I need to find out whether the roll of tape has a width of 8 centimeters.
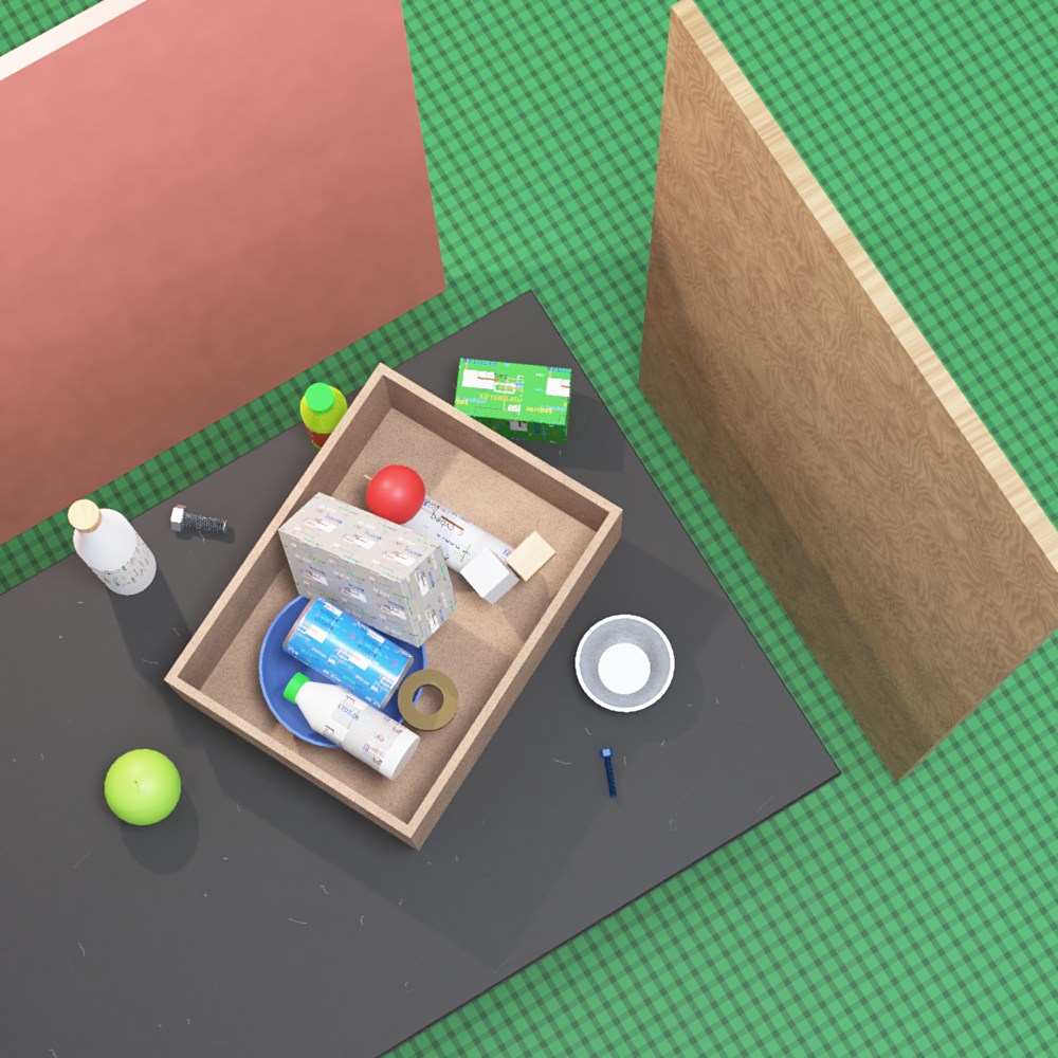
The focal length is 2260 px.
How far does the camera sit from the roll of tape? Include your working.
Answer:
True size ≈ 6.2 cm
Endpoints: (398, 700), (458, 700)
Size in pixels = 458 − 398 = 60 px
Distance = focal length × true size ÷ size in pixels = 2260 × 6.2 ÷ 60 = 233.5 cm
